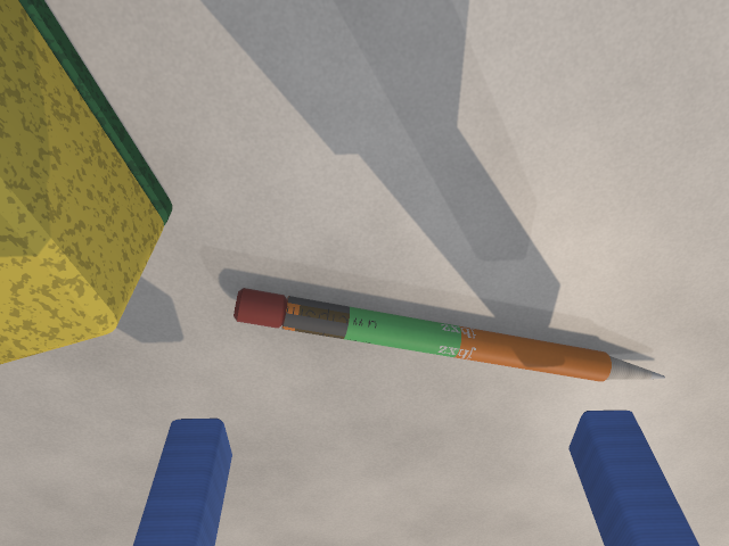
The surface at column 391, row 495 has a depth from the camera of 18.5 centimetres.
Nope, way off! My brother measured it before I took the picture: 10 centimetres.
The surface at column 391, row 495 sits 10 centimetres from the camera.
